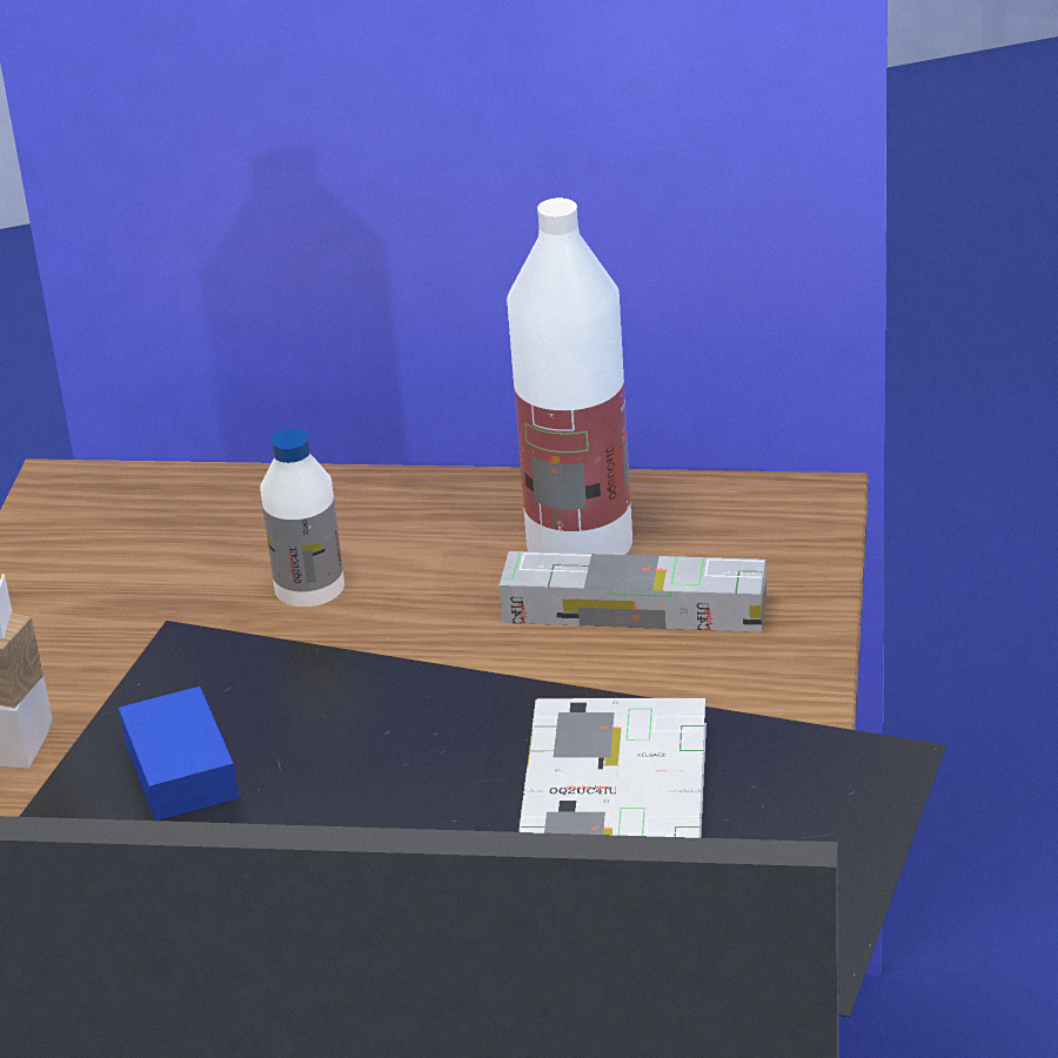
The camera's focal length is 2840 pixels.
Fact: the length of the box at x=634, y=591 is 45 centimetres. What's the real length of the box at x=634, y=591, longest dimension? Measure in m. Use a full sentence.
The longest visible dimension of the box at x=634, y=591 is 0.45 m.
